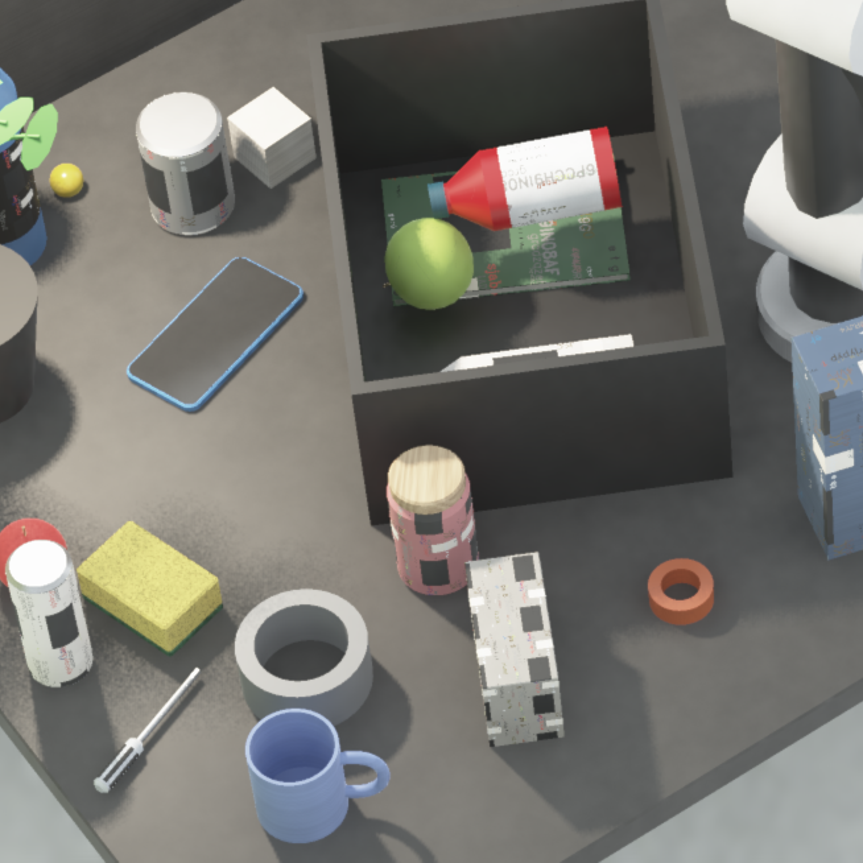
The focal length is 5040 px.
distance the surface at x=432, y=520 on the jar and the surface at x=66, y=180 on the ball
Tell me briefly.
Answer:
Straight line: 0.56 metres.
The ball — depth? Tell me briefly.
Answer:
Looks like 4.39 metres.
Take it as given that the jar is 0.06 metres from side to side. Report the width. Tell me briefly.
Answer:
0.06 metres wide.
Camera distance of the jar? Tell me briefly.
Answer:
3.75 metres from the camera.
